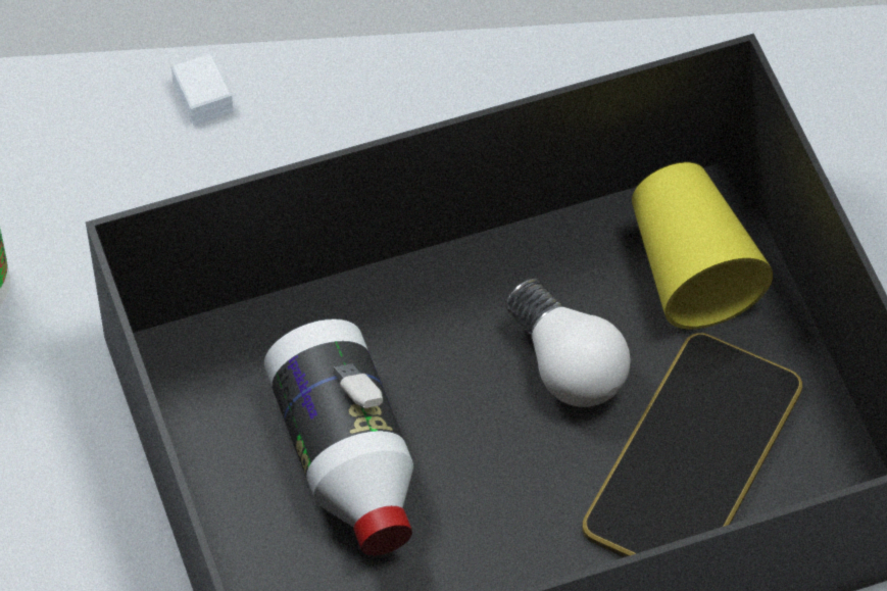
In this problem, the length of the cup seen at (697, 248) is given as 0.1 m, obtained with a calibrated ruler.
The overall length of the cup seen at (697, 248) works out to 0.1 m.
